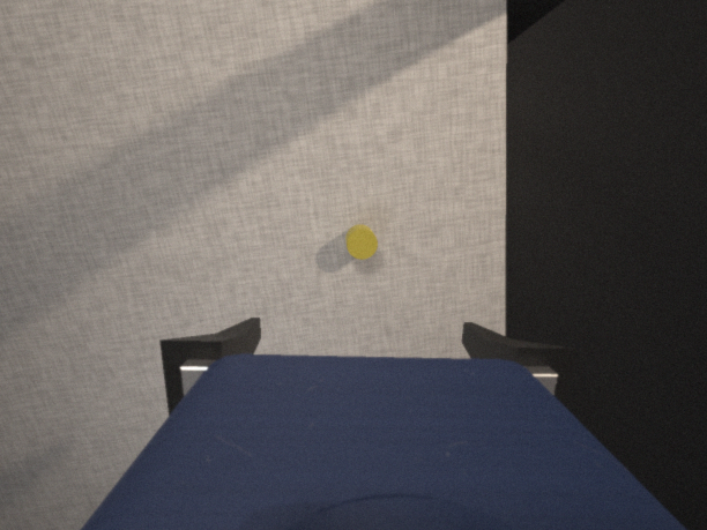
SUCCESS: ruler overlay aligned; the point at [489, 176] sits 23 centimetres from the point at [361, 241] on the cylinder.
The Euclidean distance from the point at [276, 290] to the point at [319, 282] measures 7.3 centimetres.
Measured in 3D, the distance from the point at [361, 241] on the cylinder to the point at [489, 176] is 23 centimetres.
